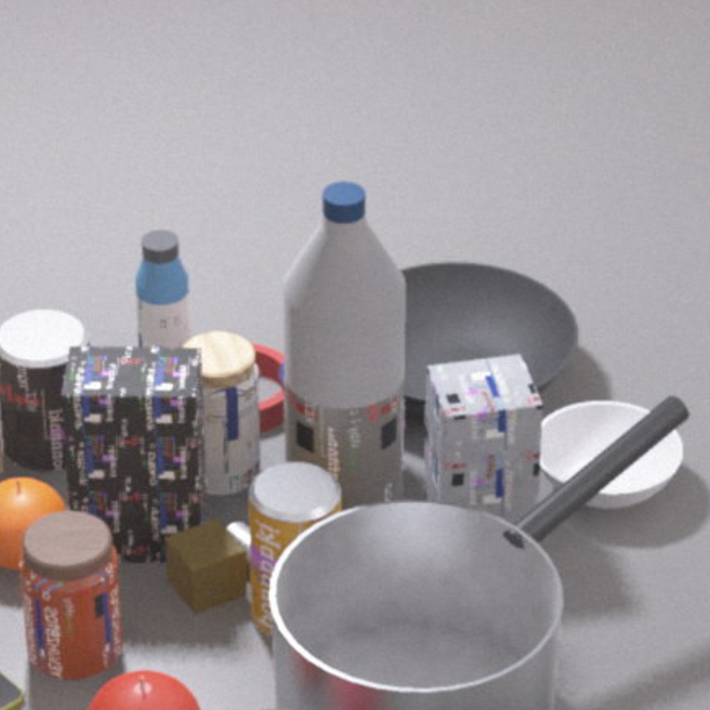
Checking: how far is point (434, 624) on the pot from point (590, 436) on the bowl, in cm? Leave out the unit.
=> 24
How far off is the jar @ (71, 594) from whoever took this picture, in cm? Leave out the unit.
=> 205
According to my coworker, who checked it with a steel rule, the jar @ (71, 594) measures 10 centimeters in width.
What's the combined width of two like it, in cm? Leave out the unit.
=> 20
